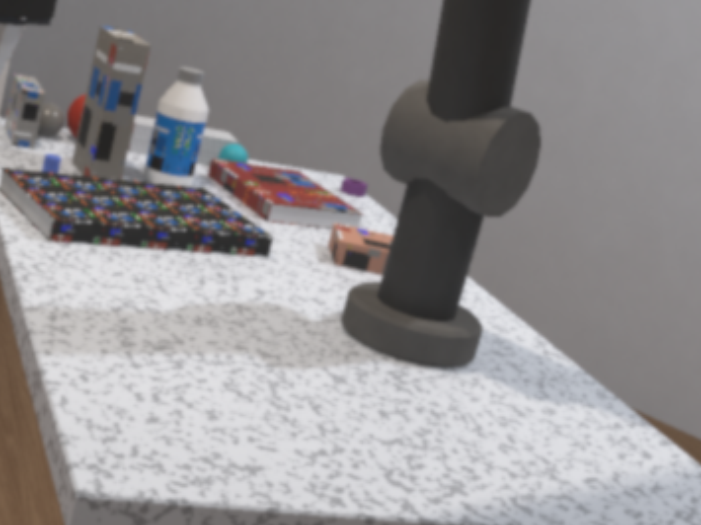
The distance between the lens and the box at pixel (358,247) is 141.2 cm.
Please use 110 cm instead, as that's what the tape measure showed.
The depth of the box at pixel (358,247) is 110 cm.
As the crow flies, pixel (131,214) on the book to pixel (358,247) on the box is 19.8 cm.
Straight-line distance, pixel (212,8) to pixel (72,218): 289.6 cm.
